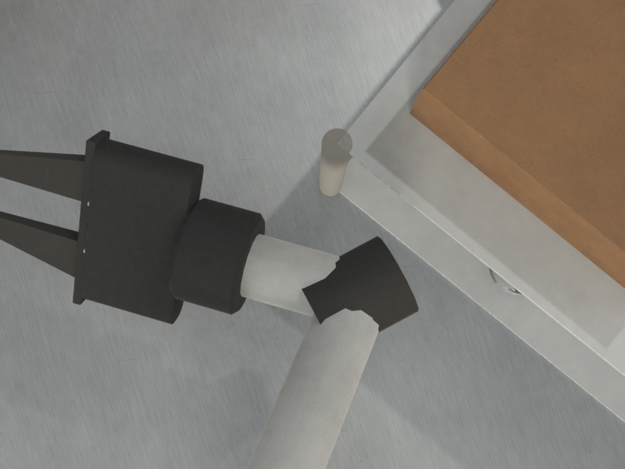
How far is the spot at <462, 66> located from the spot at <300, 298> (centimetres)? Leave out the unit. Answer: 17.1
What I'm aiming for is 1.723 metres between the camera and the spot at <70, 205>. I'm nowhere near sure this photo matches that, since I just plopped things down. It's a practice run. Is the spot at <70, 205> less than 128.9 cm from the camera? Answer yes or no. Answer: Yes.
